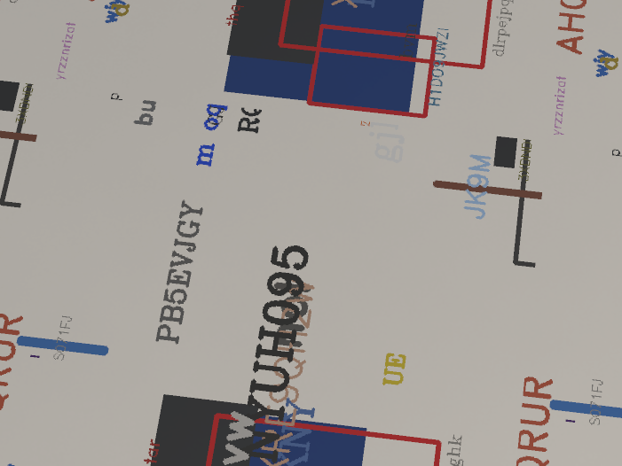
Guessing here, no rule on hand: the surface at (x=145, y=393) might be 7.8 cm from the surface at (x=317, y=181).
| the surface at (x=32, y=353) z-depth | 43.1 cm |
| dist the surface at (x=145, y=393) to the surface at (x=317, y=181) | 6.7 cm |
